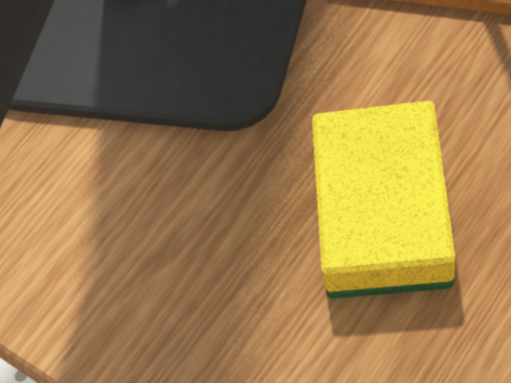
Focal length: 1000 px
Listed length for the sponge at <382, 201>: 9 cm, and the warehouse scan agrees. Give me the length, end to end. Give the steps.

Real size ≈ 9.0 cm (as stated)
There's nothing to calculate: the length is 9.0 cm.
